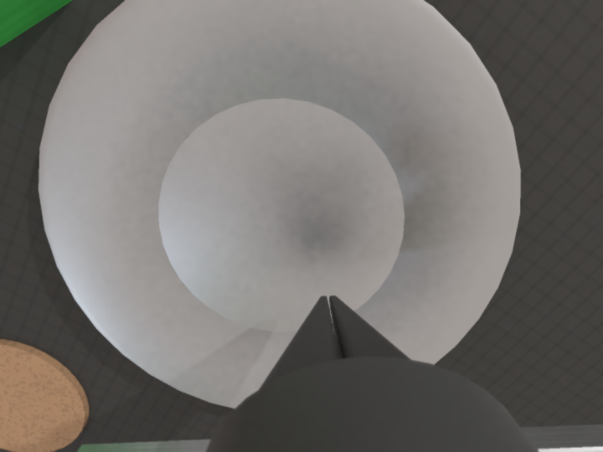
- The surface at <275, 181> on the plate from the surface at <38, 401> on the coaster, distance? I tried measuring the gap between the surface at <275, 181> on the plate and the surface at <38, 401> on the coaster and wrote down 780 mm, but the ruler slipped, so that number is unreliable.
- 216 mm.
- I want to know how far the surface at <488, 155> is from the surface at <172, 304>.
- 173 mm.
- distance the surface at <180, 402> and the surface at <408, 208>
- 191 mm.
